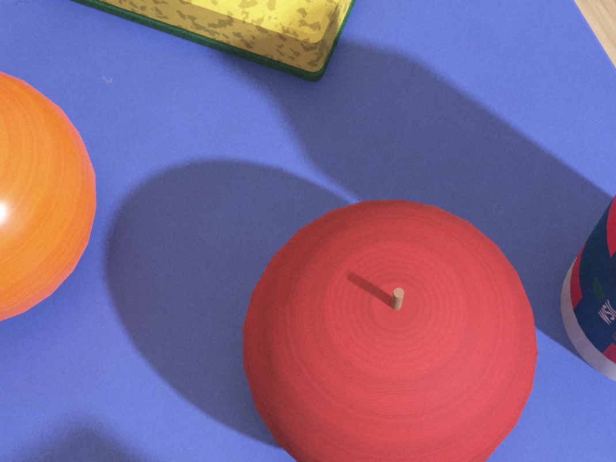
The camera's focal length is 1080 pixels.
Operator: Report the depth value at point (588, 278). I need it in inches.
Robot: 12.1 in
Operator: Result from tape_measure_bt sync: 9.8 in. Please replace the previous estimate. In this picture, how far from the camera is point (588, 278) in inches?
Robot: 9.8 in
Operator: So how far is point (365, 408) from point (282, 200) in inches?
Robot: 3.5 in
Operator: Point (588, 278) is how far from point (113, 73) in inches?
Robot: 5.7 in
